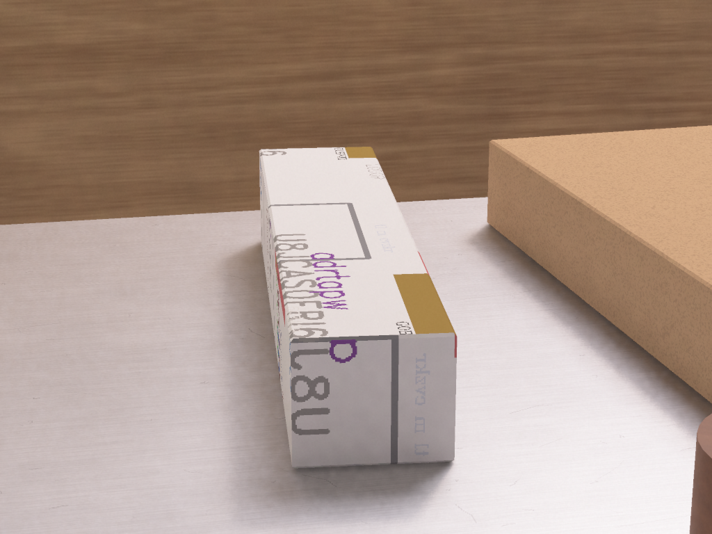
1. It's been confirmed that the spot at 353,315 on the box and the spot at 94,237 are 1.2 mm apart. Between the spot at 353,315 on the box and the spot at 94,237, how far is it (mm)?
I think there's been a mix-up: it looks like 213 mm, not 1.2 mm.
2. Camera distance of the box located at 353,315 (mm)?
Depth: 407 mm.
